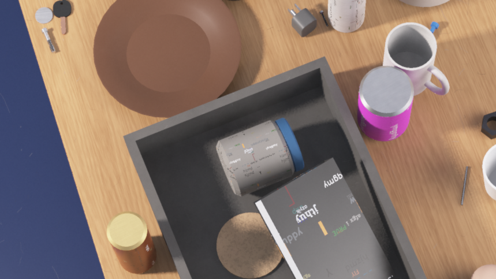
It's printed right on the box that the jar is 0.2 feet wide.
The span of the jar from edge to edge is 0.2 feet.
